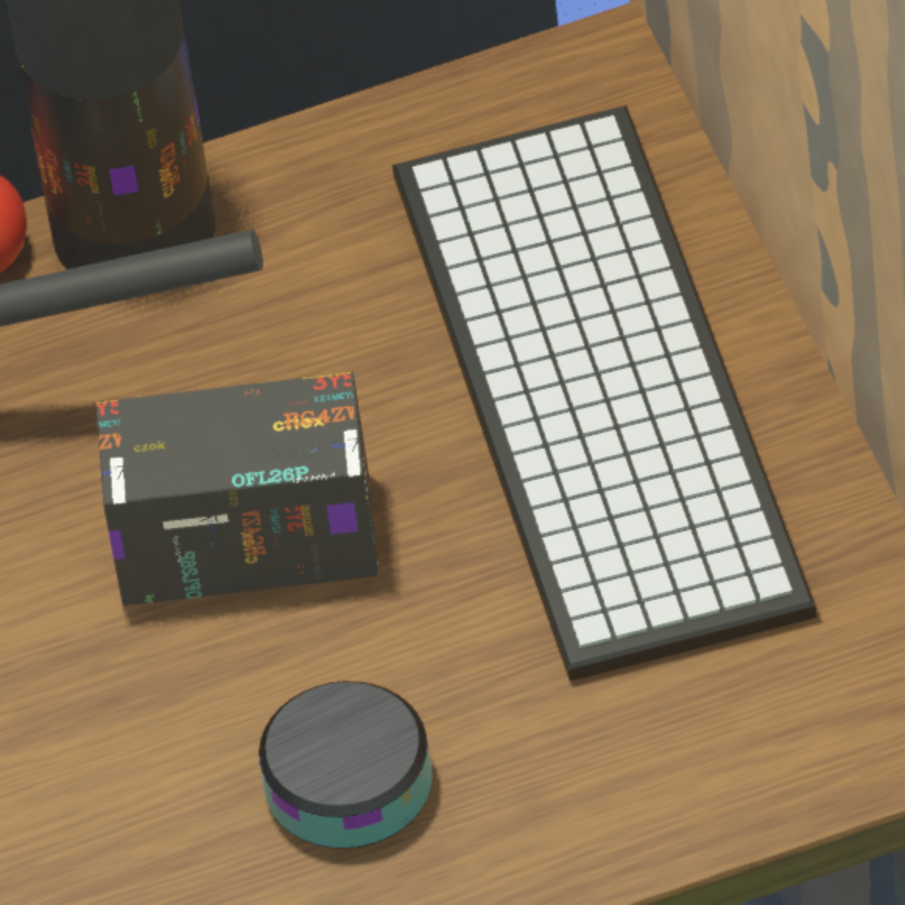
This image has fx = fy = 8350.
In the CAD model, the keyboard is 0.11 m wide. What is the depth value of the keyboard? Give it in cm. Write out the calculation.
Physical size = 11.0 cm (given)
Edge pixels: (483, 433), (718, 351)
Size in the image = √((718 − 483)² + (433 − 351)²) = 249 px
Distance from the camera = focal length × physical size ÷ size in the image = 8350 × 11.0 ÷ 249 = 368.9 cm
